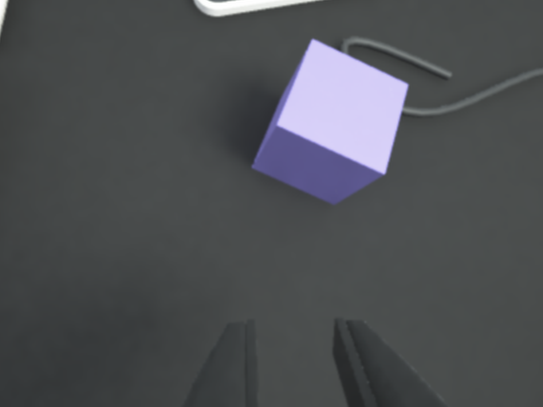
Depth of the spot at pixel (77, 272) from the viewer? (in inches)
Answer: 5.4
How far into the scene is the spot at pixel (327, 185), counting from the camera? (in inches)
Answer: 6.2
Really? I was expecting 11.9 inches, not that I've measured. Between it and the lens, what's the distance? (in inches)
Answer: 6.2
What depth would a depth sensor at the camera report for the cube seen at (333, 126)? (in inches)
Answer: 5.2
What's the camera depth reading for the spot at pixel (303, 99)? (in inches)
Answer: 5.2
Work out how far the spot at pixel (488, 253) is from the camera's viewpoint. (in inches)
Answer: 7.4
